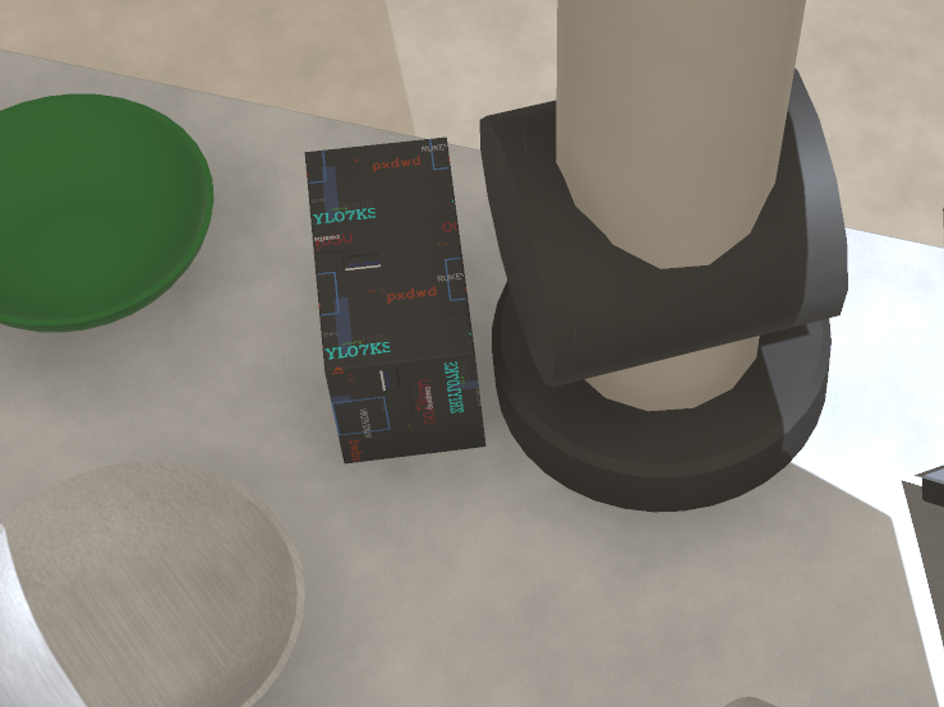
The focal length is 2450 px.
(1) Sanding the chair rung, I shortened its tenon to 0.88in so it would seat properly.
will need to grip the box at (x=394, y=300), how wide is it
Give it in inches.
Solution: About 2.3in.
